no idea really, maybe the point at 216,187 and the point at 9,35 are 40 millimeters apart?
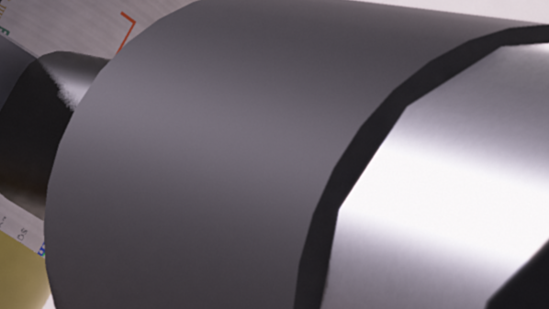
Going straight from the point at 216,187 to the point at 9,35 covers 131 millimeters.
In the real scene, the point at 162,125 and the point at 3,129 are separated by 58 millimeters, point to point.
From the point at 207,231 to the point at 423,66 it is 34 millimeters.
